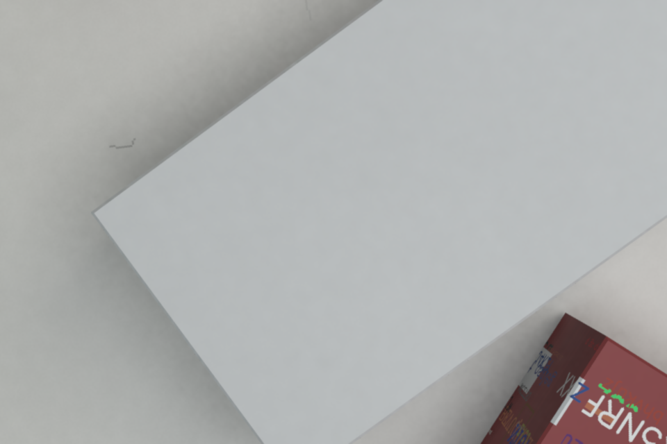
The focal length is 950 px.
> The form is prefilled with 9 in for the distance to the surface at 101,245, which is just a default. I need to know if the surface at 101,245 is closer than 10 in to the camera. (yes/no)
No.
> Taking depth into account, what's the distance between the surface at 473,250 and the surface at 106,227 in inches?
4
